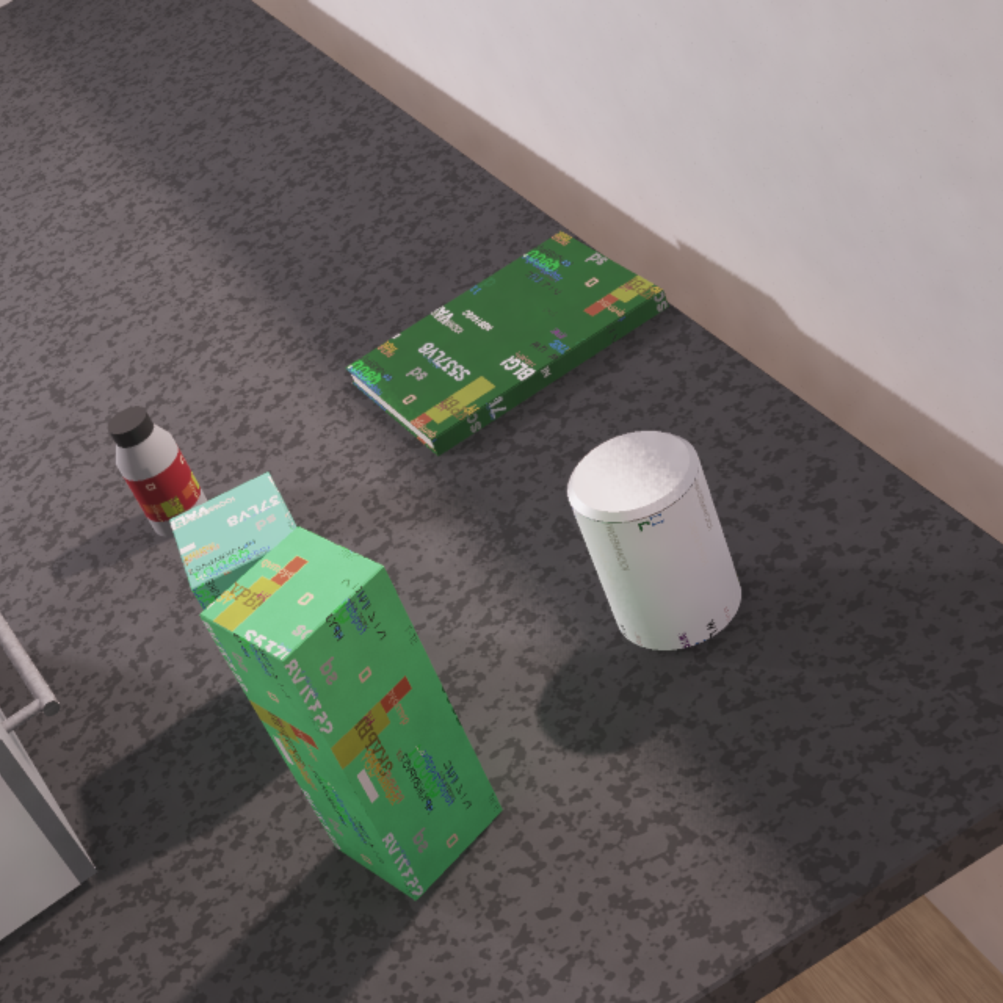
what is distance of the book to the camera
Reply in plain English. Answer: Roughly 128.4 cm from the viewpoint.
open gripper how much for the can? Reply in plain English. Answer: The can: about 7.1 cm.
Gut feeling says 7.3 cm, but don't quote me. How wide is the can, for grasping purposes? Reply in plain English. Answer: It measures about 7.1 cm.
